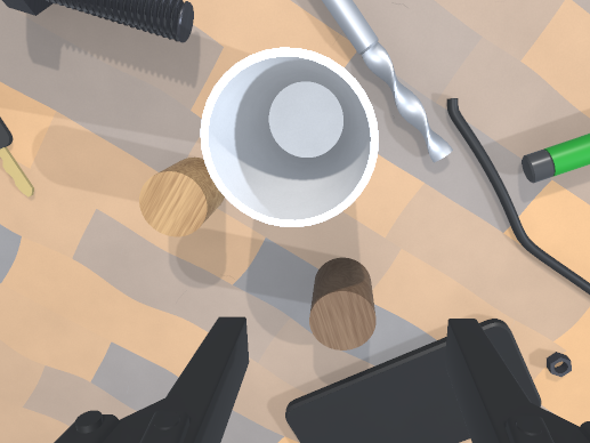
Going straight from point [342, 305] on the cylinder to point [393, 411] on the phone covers 4 inches.
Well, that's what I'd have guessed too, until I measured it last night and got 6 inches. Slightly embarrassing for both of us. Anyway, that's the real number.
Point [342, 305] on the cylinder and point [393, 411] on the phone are 6 inches apart.
